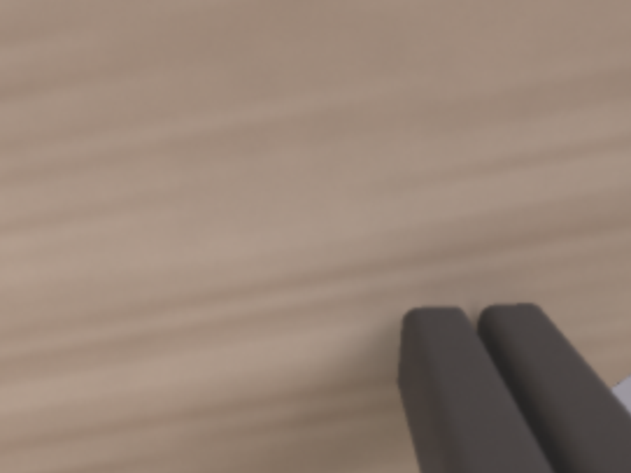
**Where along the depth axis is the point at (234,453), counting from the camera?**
approximately 103 mm

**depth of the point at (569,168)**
approximately 95 mm

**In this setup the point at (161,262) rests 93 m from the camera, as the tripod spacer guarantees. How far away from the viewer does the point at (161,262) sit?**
I think there's been a mix-up: it looks like 93 mm, not 93 m.

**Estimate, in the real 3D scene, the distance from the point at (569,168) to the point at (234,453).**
approximately 42 mm

